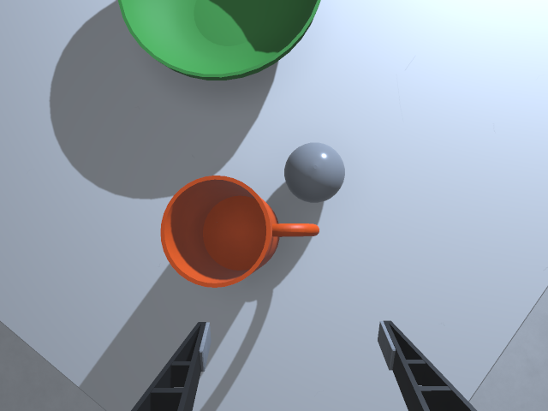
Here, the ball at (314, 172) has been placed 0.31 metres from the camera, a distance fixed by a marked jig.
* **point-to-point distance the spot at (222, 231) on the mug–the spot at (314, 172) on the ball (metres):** 0.12
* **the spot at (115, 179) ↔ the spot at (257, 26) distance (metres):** 0.22
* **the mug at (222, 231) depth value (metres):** 0.36
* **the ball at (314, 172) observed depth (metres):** 0.31
